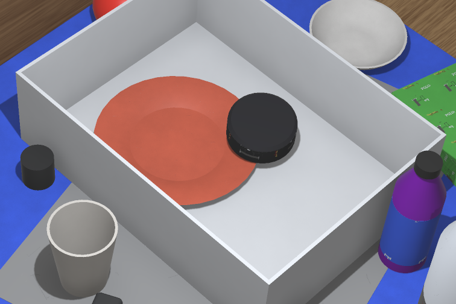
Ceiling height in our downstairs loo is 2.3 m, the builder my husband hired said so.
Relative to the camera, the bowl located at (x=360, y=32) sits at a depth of 1.82 m.
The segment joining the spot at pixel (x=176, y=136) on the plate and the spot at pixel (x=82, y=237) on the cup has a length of 0.21 m.
